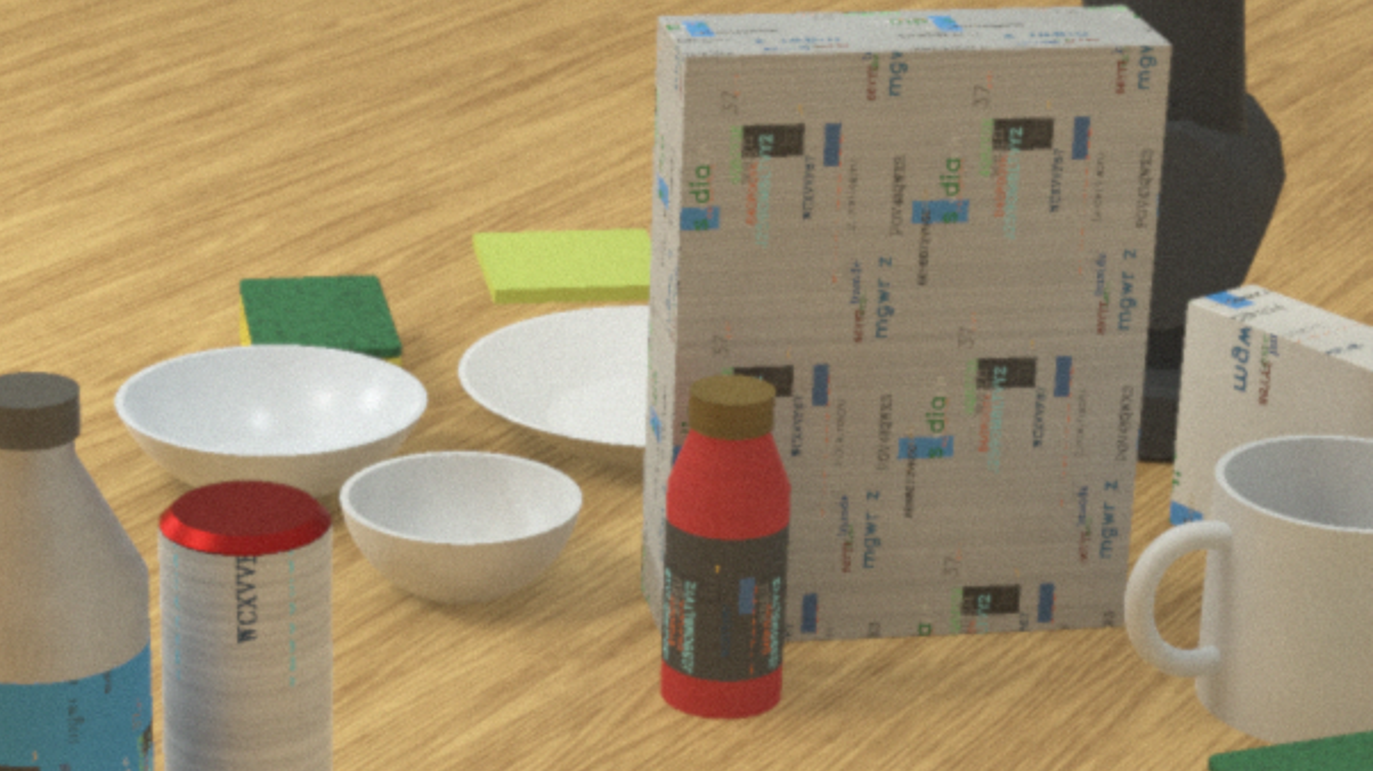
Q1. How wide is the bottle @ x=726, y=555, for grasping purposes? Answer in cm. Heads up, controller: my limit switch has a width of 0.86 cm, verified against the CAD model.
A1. About 4 cm.

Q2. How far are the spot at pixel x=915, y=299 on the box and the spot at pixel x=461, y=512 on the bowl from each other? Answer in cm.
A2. About 22 cm.

